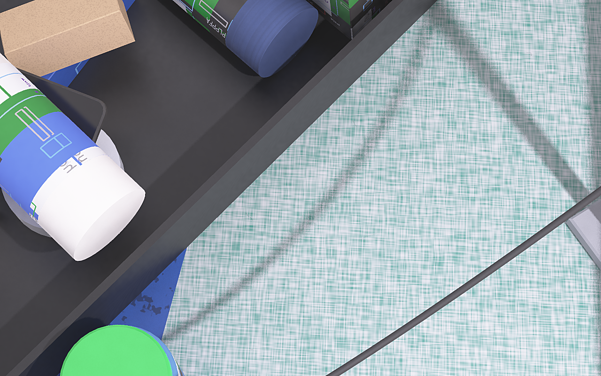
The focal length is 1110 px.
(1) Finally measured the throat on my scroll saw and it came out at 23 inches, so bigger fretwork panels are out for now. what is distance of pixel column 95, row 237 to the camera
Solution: 33.8 inches
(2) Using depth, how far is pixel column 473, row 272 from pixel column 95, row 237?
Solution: 12.6 inches
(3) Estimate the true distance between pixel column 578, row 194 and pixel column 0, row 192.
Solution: 19.8 inches
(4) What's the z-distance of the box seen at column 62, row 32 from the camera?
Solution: 36.2 inches
